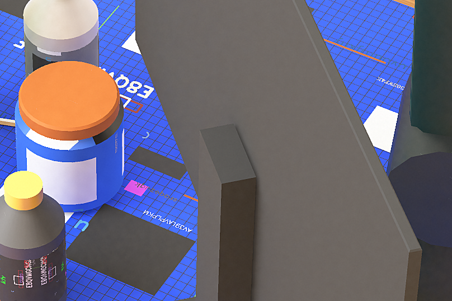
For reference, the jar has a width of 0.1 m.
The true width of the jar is 0.1 m.
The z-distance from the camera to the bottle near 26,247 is 2.4 m.
